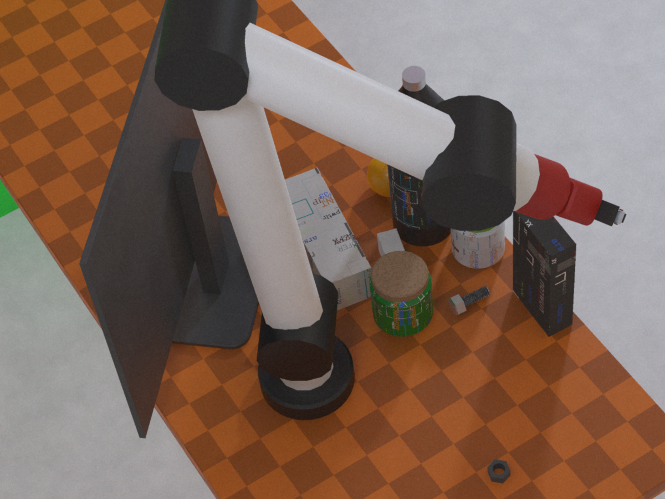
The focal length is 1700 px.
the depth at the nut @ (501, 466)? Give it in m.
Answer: 2.18
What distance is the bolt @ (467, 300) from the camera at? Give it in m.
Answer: 2.32
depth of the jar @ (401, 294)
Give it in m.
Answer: 2.24
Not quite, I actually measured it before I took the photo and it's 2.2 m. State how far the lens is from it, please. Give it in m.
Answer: 2.2
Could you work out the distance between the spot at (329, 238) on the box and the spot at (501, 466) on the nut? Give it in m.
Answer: 0.39
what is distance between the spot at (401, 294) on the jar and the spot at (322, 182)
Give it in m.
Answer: 0.24
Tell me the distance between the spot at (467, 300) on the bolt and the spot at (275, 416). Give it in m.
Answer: 0.3
